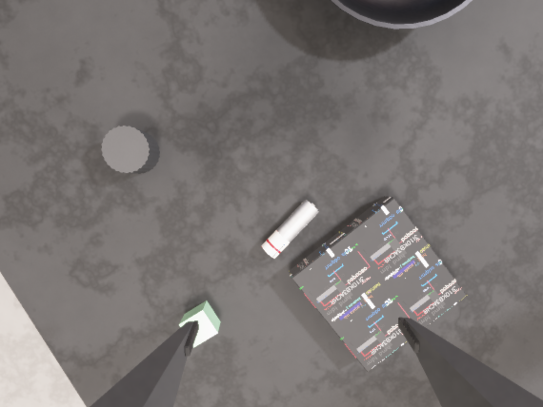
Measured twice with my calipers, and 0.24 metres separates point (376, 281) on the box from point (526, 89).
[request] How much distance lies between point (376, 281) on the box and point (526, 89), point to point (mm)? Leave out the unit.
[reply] 240
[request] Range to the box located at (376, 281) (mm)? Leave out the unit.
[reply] 328
